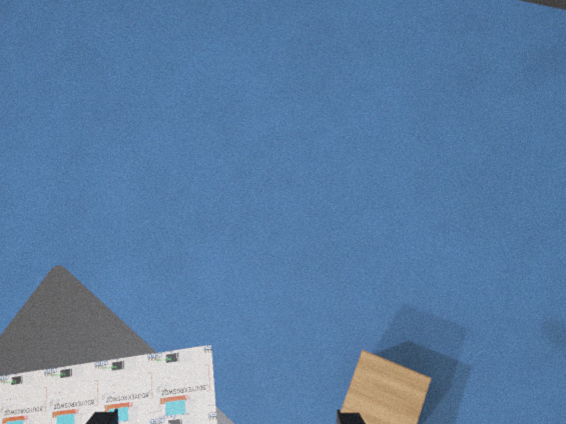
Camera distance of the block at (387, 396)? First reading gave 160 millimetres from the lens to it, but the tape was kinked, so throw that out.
about 331 millimetres
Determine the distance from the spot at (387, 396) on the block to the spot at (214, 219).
about 213 millimetres
